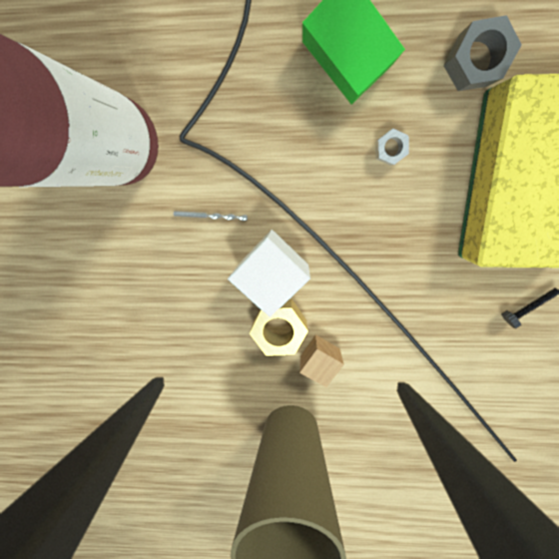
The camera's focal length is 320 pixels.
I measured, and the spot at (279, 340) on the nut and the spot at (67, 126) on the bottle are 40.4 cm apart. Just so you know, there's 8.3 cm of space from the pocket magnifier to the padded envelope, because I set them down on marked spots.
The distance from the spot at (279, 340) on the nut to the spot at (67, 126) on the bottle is 40.4 cm.
